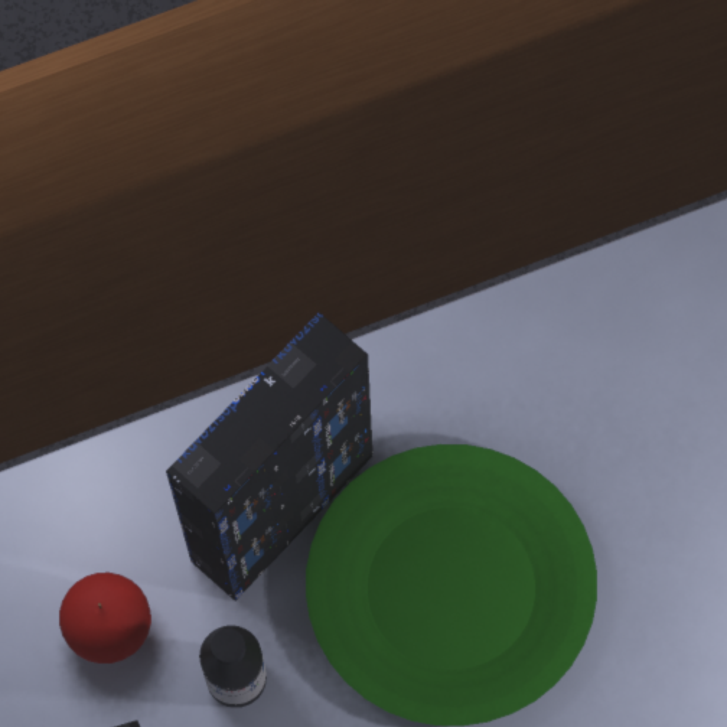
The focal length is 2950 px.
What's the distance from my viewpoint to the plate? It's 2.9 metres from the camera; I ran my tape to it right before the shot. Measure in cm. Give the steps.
Depth = 290.0 cm (your figure)
Answer: 290.0 cm
